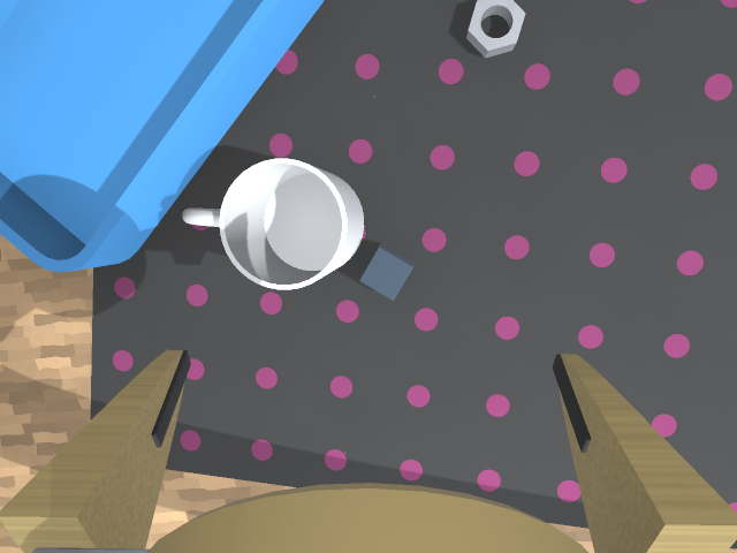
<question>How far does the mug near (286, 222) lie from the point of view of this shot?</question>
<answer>0.39 meters</answer>
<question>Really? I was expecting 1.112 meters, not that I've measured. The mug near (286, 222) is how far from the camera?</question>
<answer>0.39 meters</answer>
